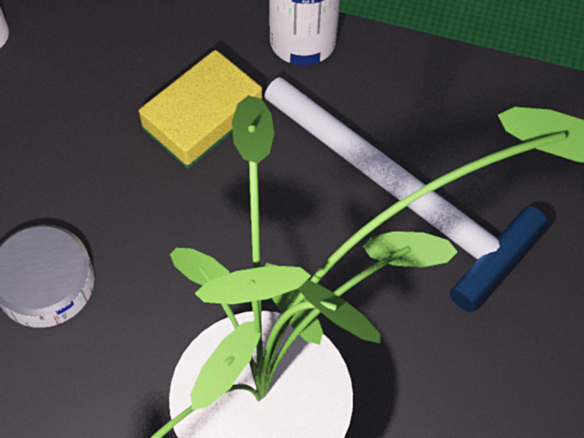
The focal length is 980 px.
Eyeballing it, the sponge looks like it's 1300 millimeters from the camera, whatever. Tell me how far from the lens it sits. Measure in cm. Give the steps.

Physical size ≈ 7.0 cm
Opposite edges: (177, 79), (225, 137)
Apparent size = √((225 − 177)² + (137 − 79)²) = 75 px
Depth = focal length × physical size / apparent size = 980 × 7.0 / 75 = 91.5 cm
